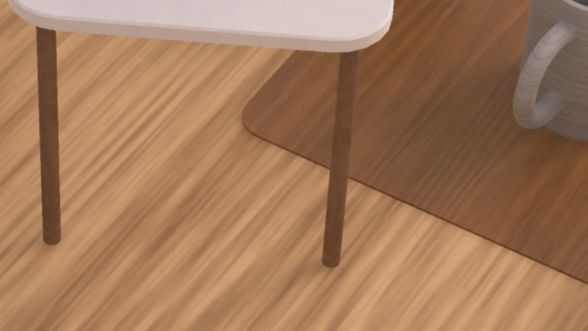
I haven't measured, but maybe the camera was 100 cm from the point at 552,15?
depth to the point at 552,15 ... 108 cm.
